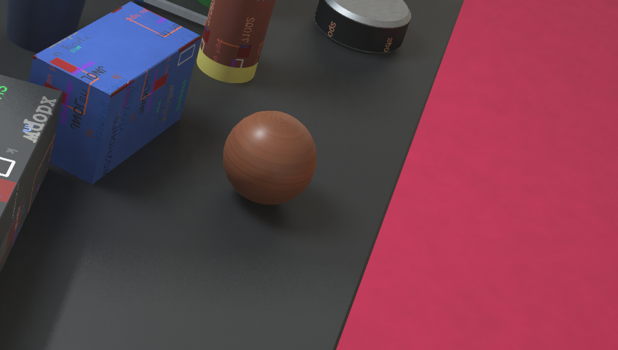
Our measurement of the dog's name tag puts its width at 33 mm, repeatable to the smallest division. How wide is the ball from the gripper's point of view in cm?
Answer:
6.5
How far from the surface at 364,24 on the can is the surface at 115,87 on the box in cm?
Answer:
34.1
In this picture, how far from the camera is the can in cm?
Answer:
111
